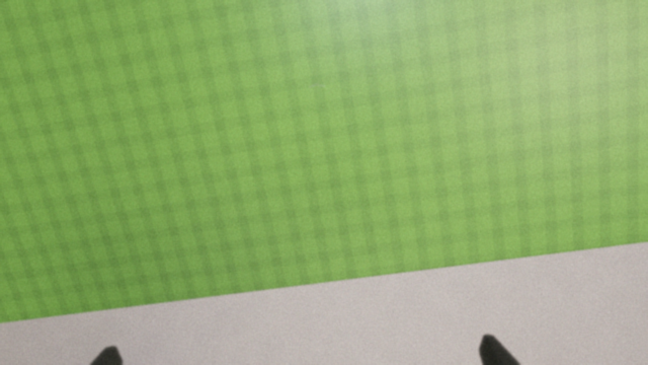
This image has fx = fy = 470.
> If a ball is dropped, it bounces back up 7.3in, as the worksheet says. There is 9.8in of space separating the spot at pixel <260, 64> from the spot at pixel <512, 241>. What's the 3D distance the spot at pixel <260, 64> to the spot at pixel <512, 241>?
9.8in
